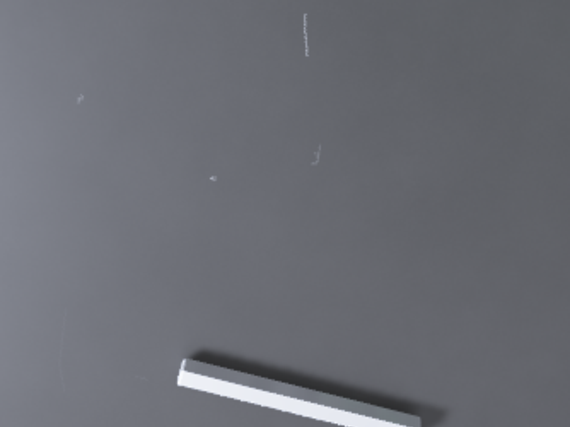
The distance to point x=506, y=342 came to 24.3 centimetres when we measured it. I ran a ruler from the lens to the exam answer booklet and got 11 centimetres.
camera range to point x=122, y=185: 22.5 centimetres
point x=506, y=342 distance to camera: 24.3 centimetres
